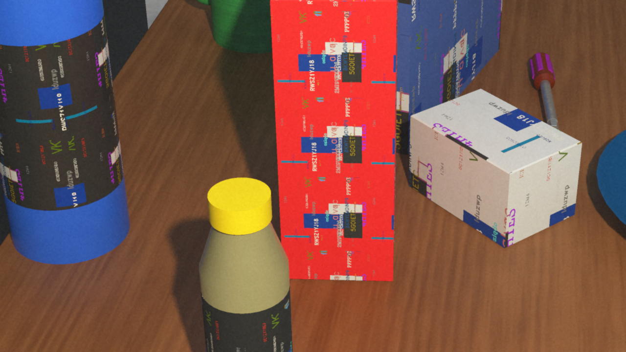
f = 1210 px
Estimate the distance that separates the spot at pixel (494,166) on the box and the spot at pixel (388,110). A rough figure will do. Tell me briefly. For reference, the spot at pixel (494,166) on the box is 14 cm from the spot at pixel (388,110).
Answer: Straight line: 14 cm.
